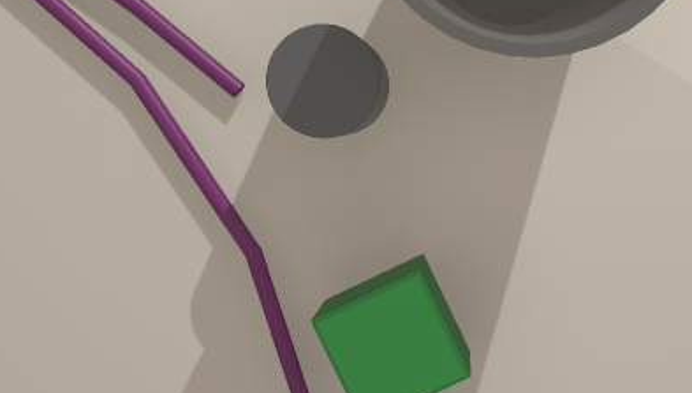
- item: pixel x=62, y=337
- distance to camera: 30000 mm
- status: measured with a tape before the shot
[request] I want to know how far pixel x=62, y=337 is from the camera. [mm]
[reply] 30000 mm can't be right. It looks like about 310 mm.
